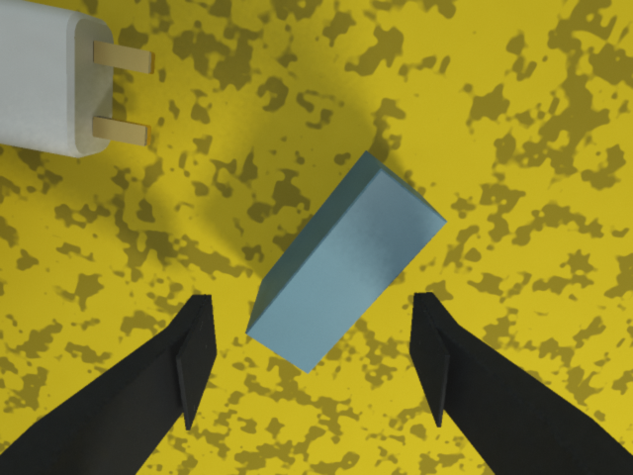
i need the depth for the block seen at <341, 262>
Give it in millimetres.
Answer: 118 millimeters
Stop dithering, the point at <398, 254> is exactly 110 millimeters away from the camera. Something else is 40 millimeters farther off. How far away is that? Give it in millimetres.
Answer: 150 millimeters
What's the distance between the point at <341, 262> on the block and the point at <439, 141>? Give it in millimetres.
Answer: 57 millimeters
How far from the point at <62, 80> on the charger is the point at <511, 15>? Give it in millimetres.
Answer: 129 millimeters
